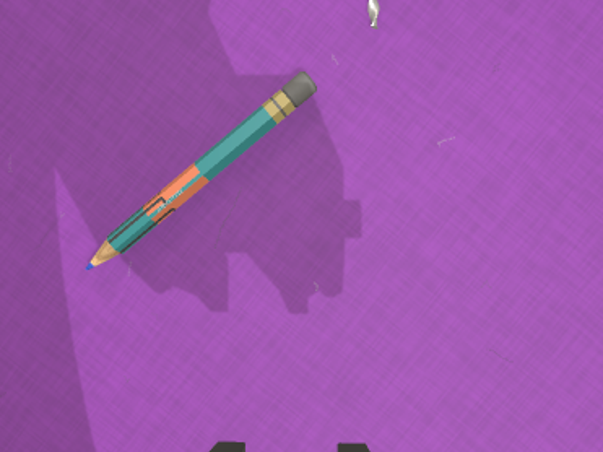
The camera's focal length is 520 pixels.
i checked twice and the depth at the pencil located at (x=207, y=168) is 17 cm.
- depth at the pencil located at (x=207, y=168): 17 cm.
